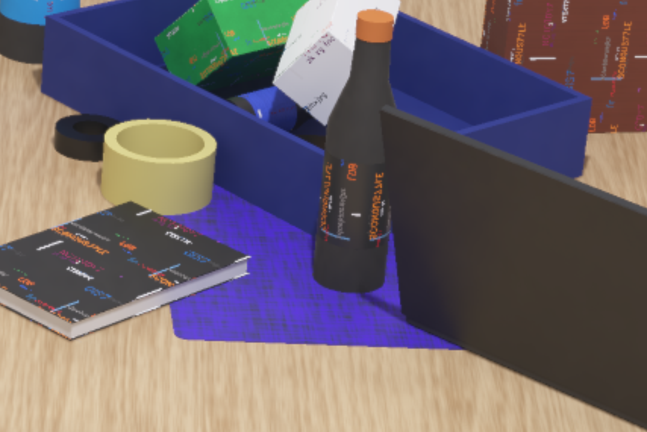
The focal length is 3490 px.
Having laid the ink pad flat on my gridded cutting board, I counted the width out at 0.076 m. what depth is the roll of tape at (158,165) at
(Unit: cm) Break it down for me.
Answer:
Actual span ≈ 9.3 cm
Opposite edges: (104, 162), (212, 171)
Span in the image = √((212 − 104)² + (171 − 162)²) = 108 px
Distance from the camera = focal length × actual span / span in the image = 3490 × 9.3 / 108 = 300.5 cm
